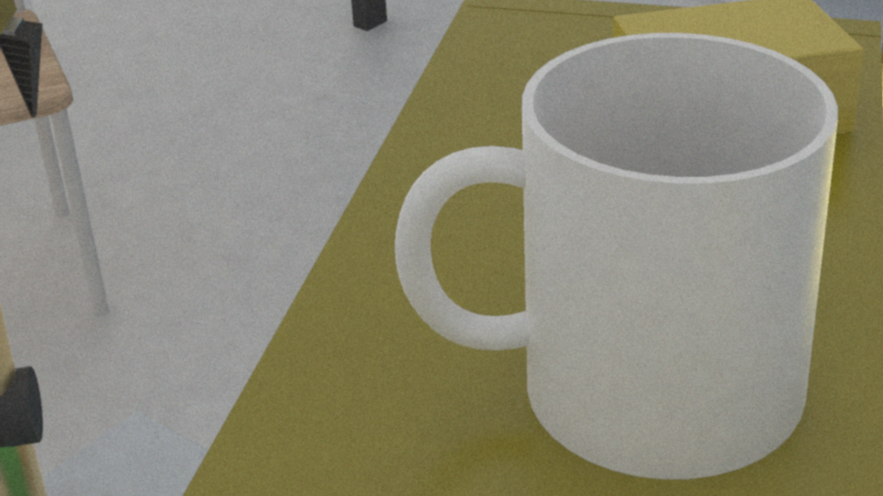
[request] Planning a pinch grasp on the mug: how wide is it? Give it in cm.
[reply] ~11.7cm
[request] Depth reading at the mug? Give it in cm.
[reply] ~36cm
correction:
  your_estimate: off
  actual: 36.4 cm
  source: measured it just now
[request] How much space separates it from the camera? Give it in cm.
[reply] 36.4cm
